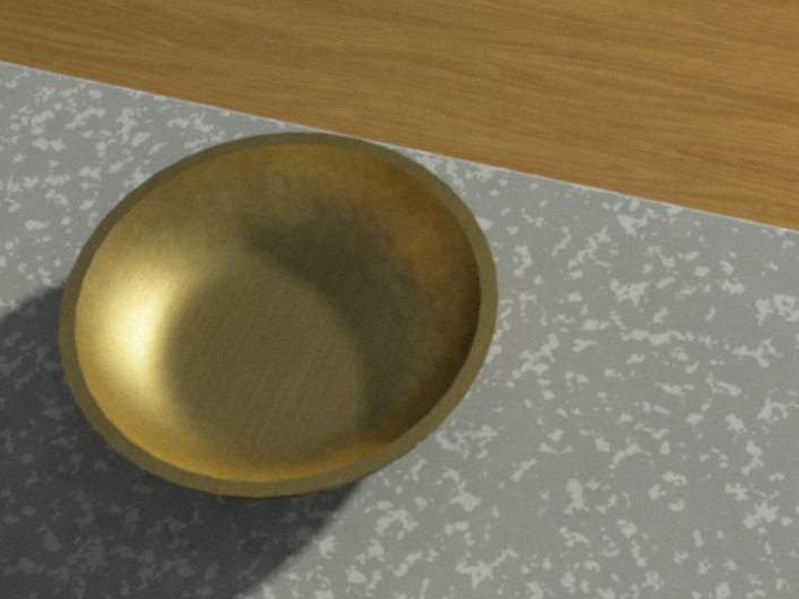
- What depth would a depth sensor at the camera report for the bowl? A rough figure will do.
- 39 cm.
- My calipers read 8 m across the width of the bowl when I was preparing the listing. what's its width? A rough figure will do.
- 8 m can't be right. It looks like about 8 cm.
